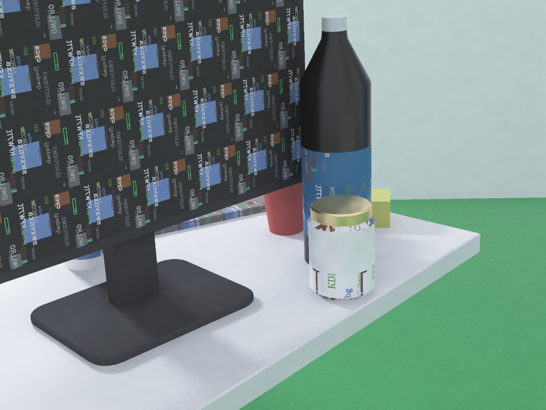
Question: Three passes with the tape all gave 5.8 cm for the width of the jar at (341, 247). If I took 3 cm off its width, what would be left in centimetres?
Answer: That would be 2.8 cm.

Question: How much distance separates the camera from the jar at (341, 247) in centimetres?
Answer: It's 72.1 cm away.

